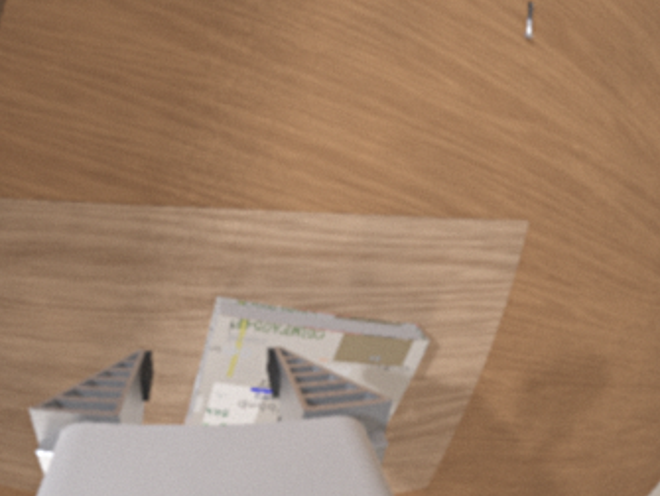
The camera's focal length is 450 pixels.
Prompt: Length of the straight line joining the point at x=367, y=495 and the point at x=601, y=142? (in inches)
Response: 11.1 in

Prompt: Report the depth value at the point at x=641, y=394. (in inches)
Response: 16.6 in

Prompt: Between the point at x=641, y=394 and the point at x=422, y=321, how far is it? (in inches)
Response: 14.4 in

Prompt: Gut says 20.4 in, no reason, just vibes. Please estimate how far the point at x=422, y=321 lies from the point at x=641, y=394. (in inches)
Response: 14.4 in

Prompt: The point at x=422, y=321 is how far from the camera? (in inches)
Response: 10.7 in

